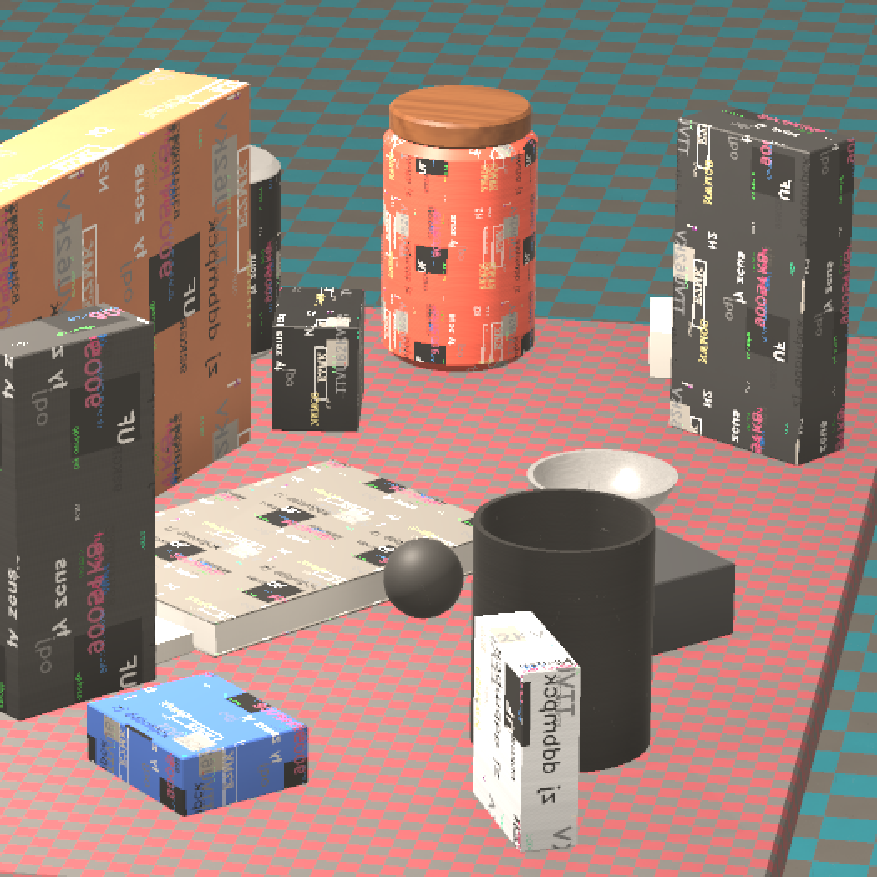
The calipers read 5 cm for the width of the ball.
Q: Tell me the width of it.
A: 5 cm
